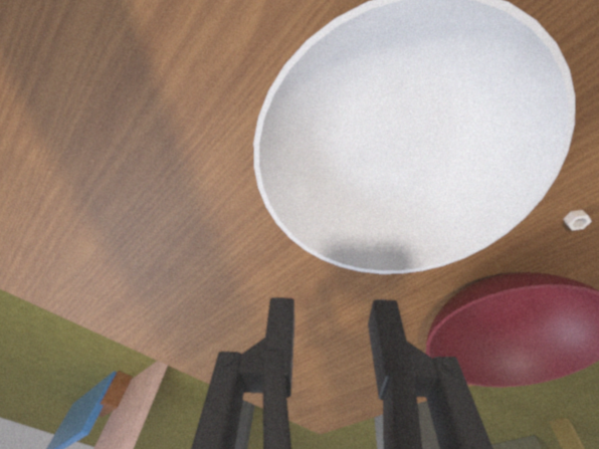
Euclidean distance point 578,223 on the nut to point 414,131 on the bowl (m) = 0.153
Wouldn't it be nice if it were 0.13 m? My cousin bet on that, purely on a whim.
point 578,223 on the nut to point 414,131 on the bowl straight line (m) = 0.153
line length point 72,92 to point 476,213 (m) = 0.281
